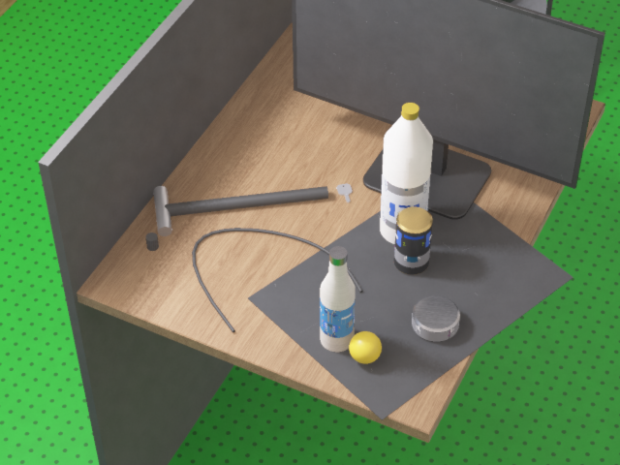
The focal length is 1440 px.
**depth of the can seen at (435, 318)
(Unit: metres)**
2.56

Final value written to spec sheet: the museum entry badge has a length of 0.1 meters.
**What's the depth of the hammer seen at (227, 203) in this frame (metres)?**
2.78

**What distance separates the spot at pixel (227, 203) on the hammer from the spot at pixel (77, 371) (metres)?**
1

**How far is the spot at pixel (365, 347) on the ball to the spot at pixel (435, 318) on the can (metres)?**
0.15

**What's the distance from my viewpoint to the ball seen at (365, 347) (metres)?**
2.5

